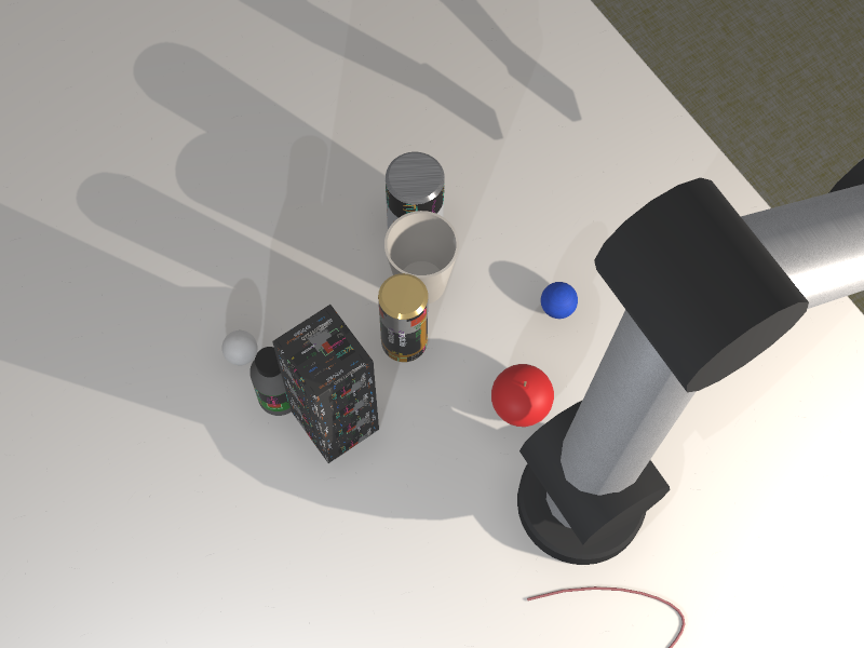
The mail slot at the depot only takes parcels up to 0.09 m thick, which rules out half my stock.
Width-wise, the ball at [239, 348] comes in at 0.04 m.
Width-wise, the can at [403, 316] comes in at 0.05 m.
